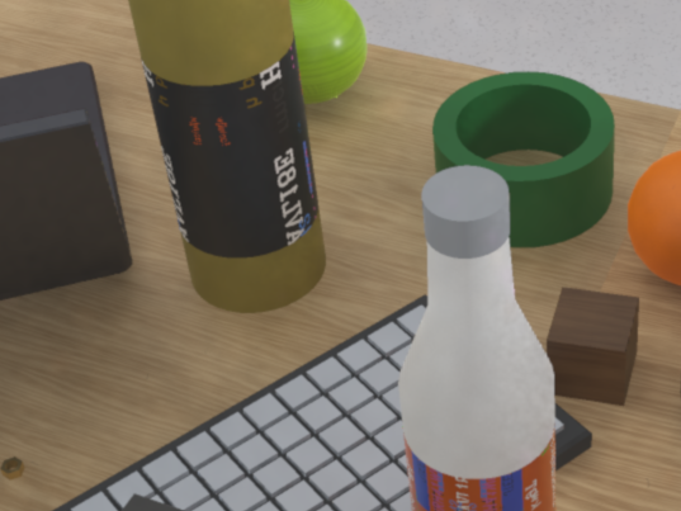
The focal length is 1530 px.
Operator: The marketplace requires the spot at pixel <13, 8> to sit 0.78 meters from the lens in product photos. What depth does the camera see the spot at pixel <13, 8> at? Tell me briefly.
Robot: Depth: 1.088 meters.
